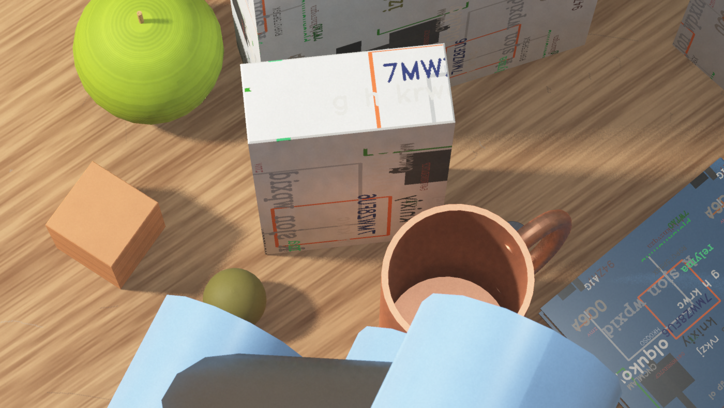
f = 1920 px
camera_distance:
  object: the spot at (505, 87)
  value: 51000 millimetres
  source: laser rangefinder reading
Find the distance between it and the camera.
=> I think there's been a mix-up: it looks like 1019 millimetres, not 51000 millimetres.
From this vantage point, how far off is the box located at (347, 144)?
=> Roughly 846 millimetres.
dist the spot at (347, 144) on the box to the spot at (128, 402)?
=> Roughly 148 millimetres.
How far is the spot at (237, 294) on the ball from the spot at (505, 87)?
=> Roughly 187 millimetres.
